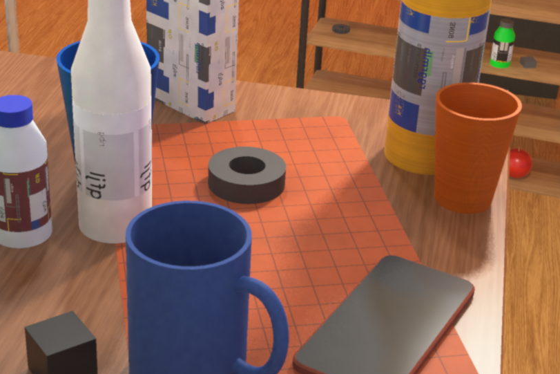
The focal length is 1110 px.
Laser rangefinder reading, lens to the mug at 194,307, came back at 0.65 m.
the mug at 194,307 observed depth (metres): 0.65
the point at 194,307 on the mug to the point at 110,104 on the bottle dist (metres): 0.205
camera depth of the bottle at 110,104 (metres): 0.793
